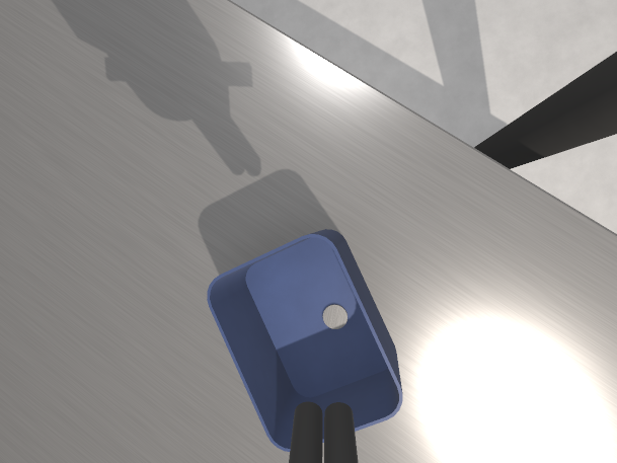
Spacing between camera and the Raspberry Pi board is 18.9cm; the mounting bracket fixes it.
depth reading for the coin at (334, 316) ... 34.2cm
